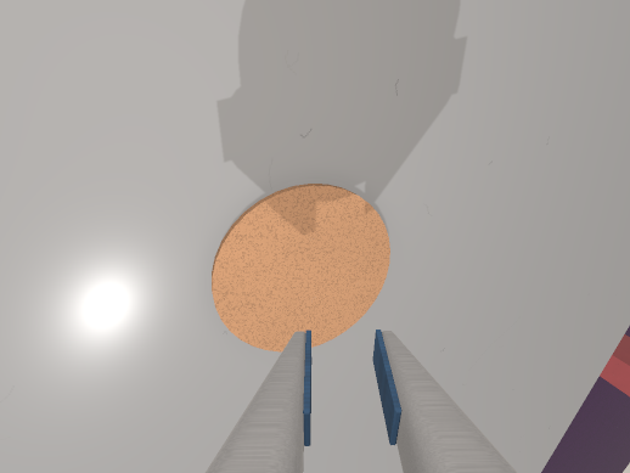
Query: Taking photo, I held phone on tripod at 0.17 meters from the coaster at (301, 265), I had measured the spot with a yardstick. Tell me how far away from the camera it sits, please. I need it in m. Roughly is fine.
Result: 0.17 meters
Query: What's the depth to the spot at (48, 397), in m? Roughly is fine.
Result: 0.15 meters
